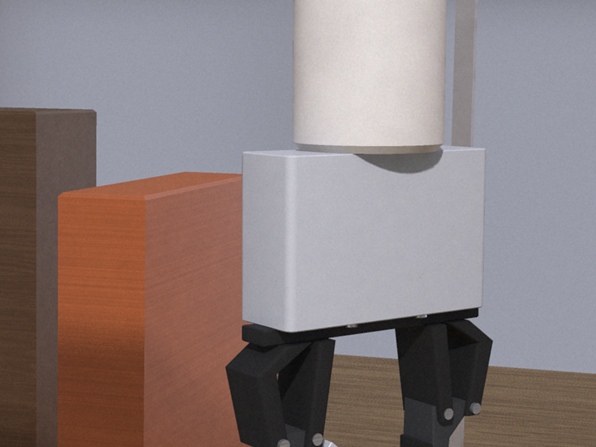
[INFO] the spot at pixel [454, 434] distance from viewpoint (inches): 139
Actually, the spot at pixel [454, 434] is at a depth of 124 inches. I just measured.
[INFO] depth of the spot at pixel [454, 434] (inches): 124
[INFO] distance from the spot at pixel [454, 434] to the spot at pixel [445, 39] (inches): 110
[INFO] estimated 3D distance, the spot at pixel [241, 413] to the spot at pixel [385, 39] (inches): 5
